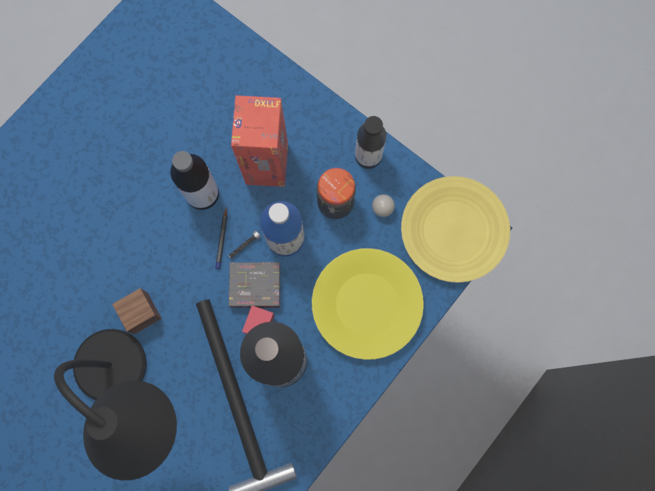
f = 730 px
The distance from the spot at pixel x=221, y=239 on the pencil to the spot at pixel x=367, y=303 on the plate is 11 in.
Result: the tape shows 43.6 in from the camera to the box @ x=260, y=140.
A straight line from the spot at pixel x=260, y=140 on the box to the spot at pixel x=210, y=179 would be 5.7 in long.
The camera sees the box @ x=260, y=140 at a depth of 43.6 in.
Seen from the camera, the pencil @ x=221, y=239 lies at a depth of 50.4 in.
